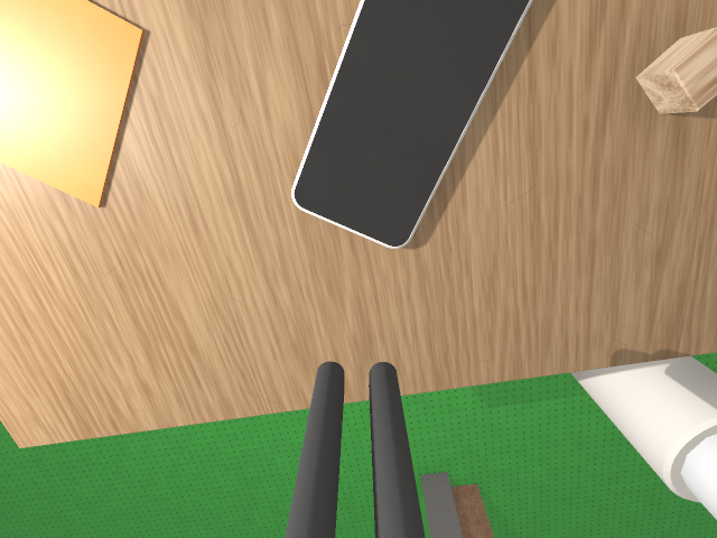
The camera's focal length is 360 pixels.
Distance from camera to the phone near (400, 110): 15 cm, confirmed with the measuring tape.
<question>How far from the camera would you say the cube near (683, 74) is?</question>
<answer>13.1 cm</answer>
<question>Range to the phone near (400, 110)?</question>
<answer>15 cm</answer>
